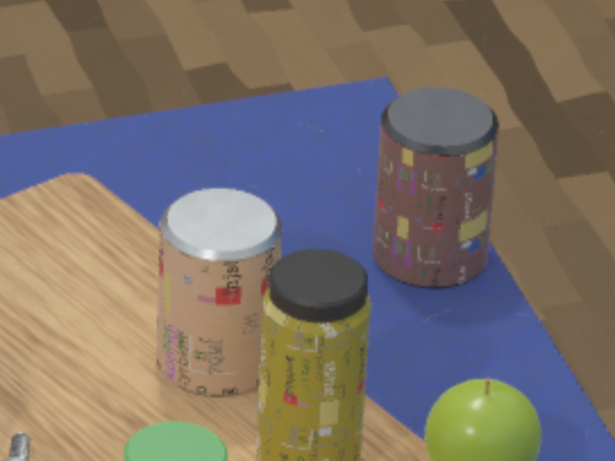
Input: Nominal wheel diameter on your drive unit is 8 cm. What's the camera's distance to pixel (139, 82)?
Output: 437 cm
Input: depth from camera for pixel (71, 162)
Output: 320 cm
